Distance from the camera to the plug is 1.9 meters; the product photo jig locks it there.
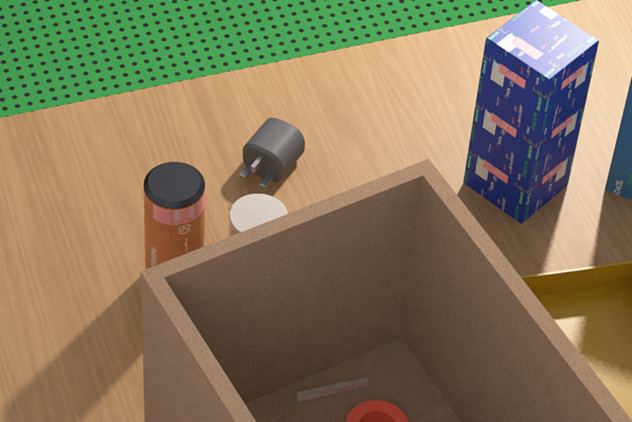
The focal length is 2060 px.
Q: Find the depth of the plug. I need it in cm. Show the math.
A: Distance ≈ 190.0 cm (your figure)
There's nothing to calculate: the depth is 190.0 cm.
